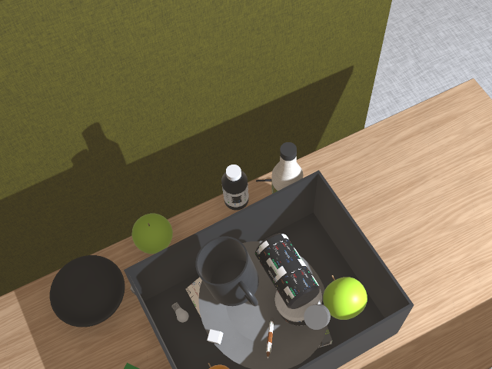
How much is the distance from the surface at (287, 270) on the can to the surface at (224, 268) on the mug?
13 cm.
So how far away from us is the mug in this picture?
120 cm.
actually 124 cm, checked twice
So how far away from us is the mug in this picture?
124 cm.
